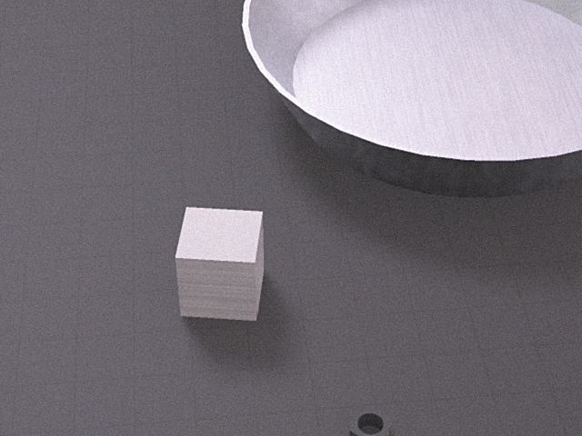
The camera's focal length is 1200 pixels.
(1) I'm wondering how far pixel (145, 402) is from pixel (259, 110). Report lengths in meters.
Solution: ~0.207 metres
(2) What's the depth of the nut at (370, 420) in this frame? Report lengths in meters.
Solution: ~0.497 metres
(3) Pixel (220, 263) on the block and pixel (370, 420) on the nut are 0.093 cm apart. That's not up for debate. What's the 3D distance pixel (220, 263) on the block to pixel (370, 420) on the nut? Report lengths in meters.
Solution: It looks closer to 0.093 metres, so I'd double-check that 0.093 cm.
